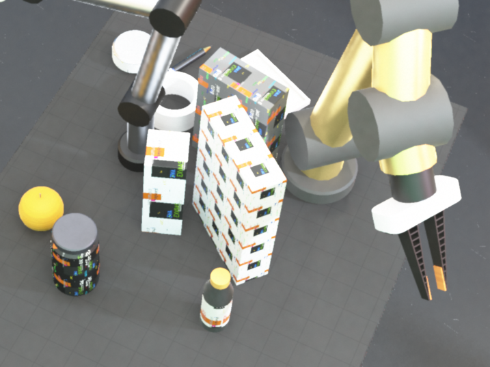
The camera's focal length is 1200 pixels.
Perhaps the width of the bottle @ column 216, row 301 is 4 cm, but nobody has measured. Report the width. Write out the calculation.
Depth ≈ 185.1 cm
Edges: (202, 298), (231, 302)
Apparent span = √((231 - 202)² + (302 - 298)²) = 29 px
Physical span = depth · apparent span / focal length = 185.1 · 29 / 1200 = 4.5 cm
